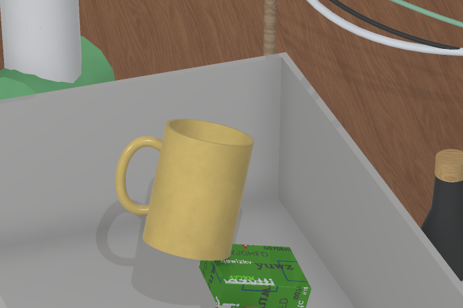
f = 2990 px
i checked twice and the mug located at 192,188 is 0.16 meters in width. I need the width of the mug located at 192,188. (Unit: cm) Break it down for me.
True span ~ 16.0 cm (as stated)
No estimate is needed, so the answer is 16.0 cm.
